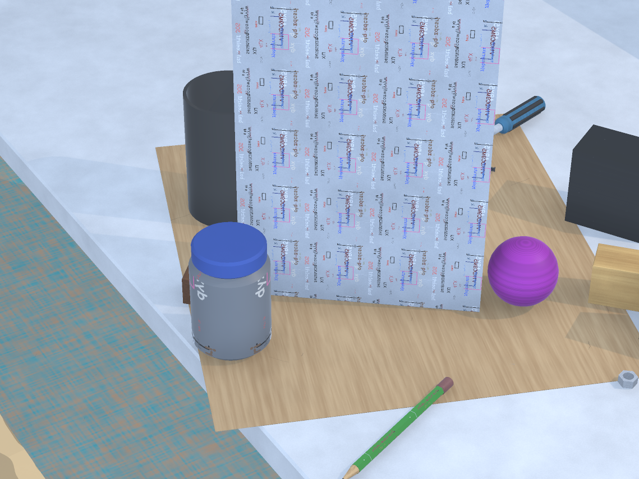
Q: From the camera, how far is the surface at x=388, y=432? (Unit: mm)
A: 1160
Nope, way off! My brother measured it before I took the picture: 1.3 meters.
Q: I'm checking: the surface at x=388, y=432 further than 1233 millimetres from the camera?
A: Yes
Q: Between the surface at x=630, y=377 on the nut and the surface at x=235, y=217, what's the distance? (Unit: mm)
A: 413
